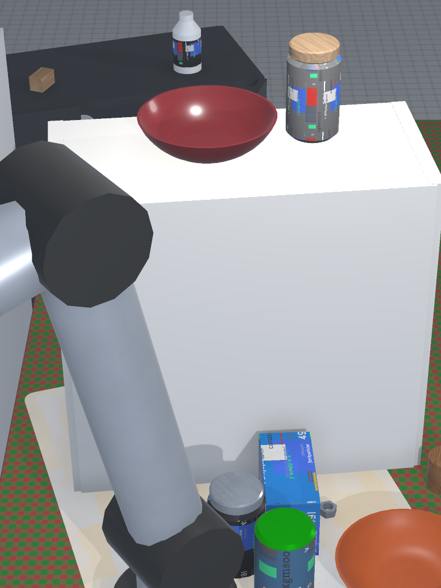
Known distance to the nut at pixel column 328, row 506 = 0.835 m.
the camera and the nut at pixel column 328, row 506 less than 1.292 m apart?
Yes

